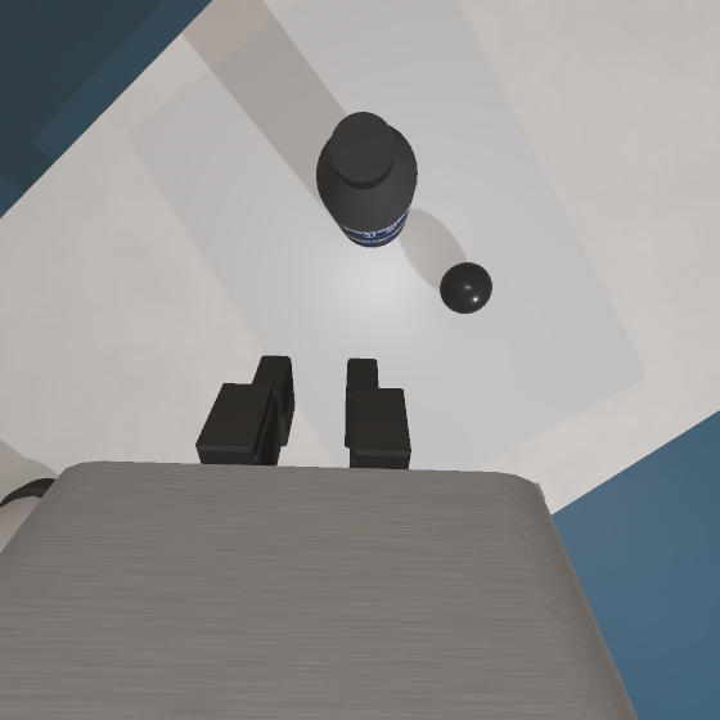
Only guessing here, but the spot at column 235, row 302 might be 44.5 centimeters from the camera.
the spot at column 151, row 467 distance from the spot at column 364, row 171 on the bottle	15.1 centimeters
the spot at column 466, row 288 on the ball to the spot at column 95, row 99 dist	141.4 centimeters
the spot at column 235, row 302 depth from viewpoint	33.6 centimeters
